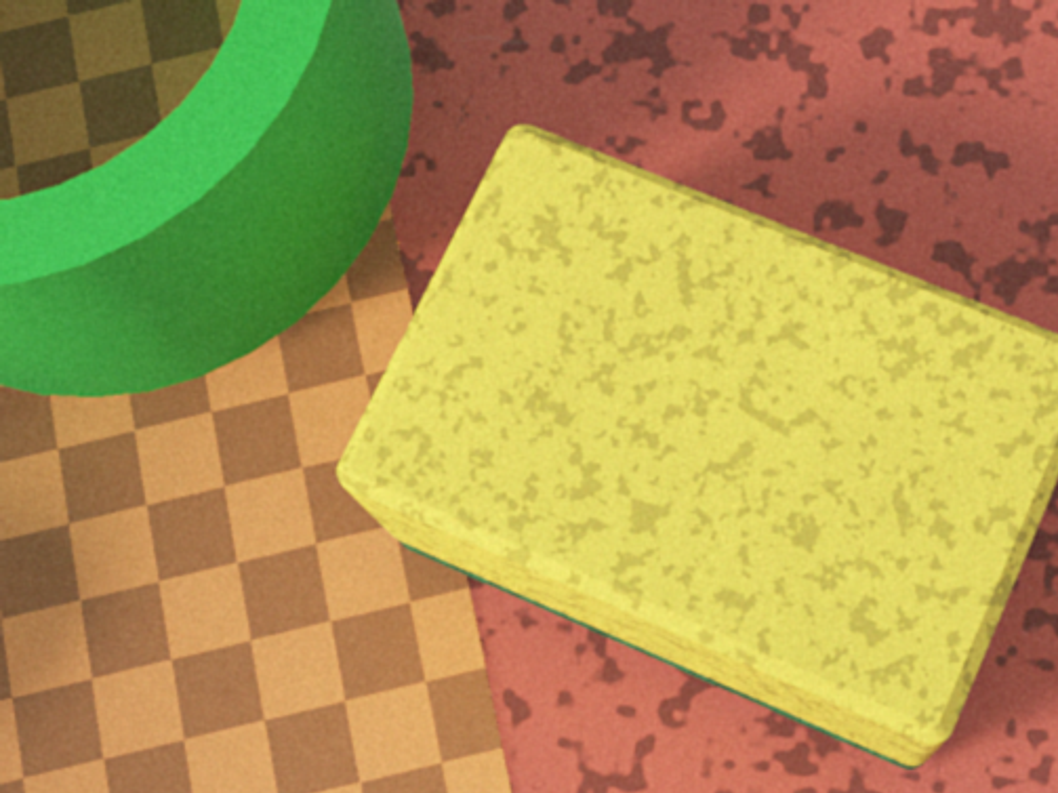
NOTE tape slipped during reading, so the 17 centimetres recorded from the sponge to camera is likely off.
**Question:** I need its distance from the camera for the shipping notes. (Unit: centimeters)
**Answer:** Around 22.2 centimetres

